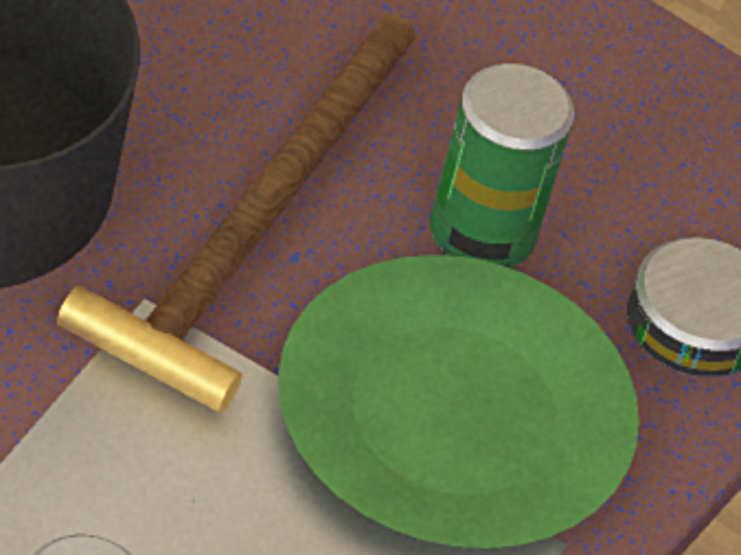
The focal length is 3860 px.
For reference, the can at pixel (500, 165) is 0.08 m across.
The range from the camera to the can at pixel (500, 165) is 2.76 m.
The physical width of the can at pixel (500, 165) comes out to 0.08 m.
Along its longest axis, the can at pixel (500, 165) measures 0.15 m.
